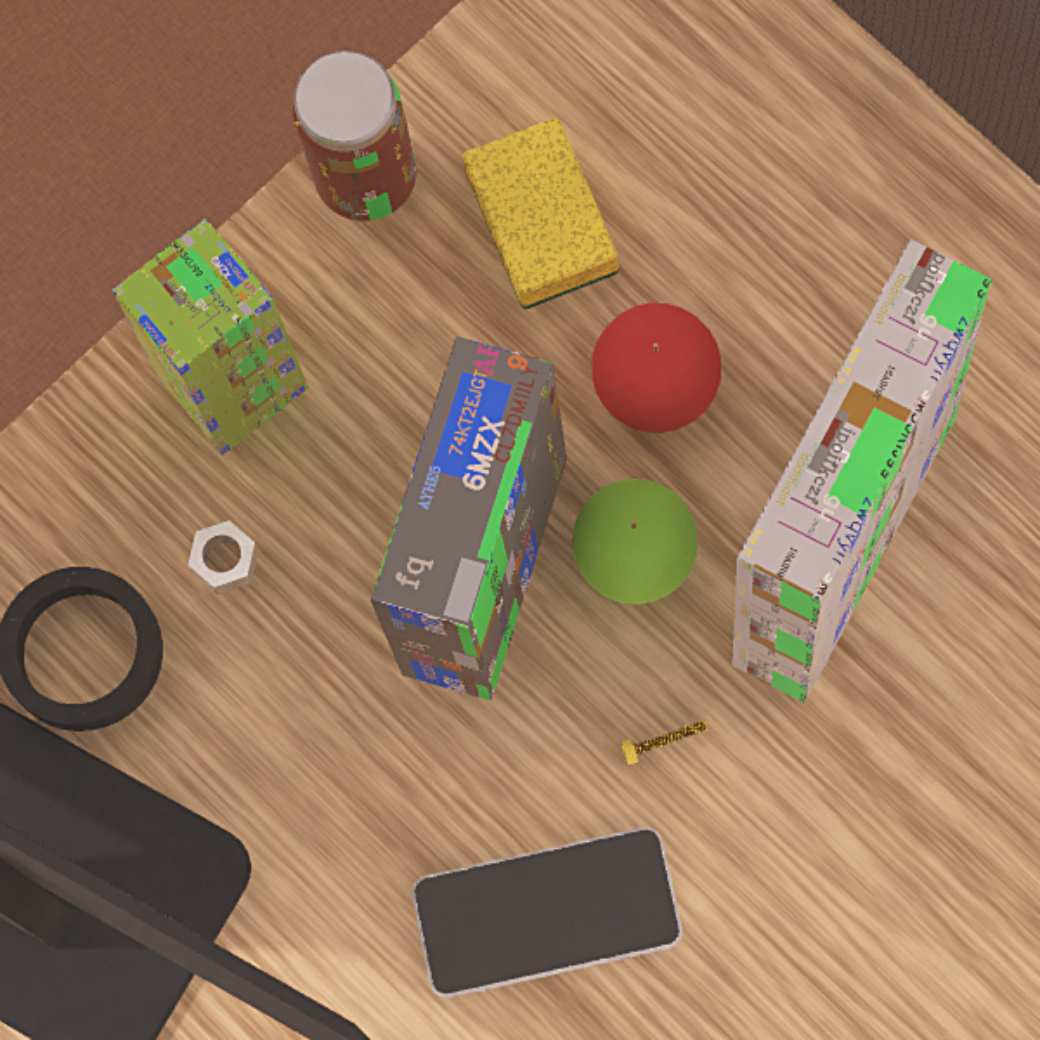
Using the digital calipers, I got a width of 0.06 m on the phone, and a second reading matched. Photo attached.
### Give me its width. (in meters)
0.06

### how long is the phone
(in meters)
0.12

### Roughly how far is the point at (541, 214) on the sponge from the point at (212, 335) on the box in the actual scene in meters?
0.22

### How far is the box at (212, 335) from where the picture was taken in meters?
1.54

